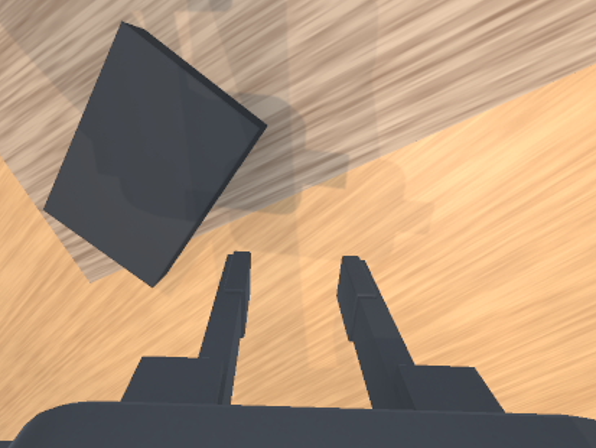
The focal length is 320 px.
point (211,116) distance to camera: 175 mm
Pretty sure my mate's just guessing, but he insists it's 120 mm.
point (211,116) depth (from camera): 175 mm
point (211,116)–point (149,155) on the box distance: 47 mm
